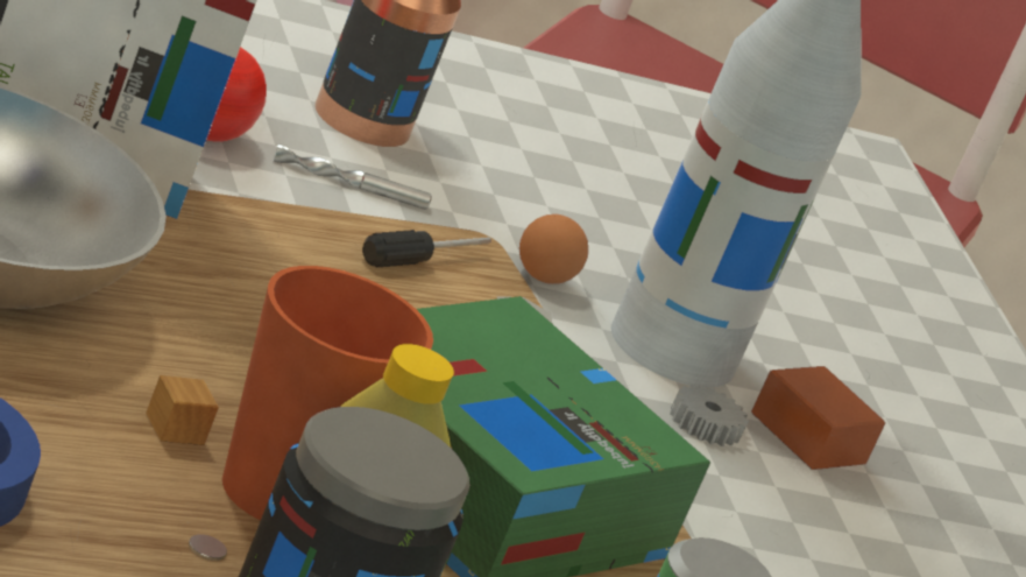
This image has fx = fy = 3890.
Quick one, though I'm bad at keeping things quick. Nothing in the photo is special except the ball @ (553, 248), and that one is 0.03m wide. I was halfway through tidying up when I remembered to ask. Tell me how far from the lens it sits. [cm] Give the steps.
Real size ≈ 3.0 cm (your figure)
Endpoints: (519, 249), (588, 249)
Apparent size = 588 - 519 = 69 px
Depth = focal length × real size / apparent size = 3890 × 3.0 / 69 = 169.1 cm
